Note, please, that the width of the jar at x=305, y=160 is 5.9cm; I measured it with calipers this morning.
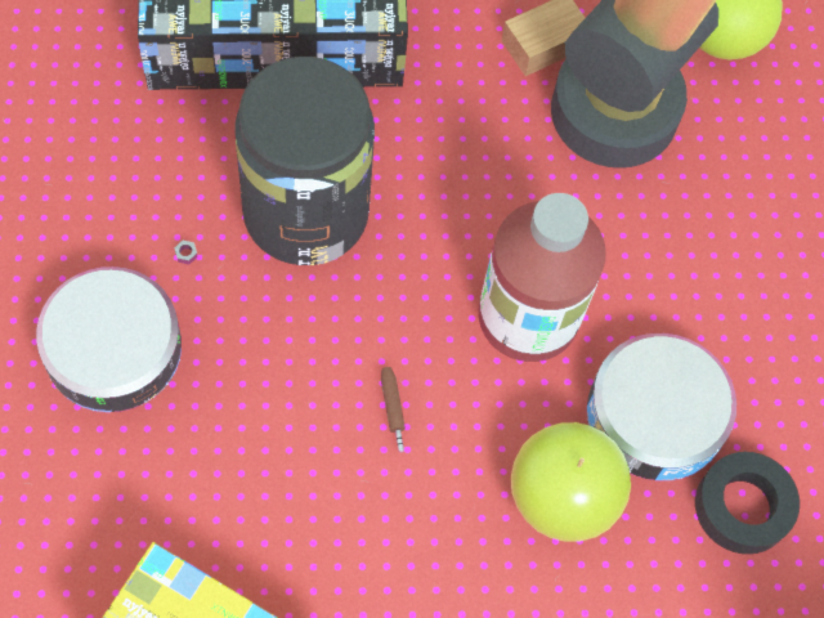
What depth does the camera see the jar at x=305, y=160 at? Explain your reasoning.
Physical span ~ 5.9 cm (as stated)
Edge pixels: (237, 160), (372, 160)
Apparent span = 372 - 237 = 135 px
Focal length ~ 1530 px
Distance from the camera = focal length * physical span / apparent span = 1530 * 5.9 / 135 = 66.9 cm
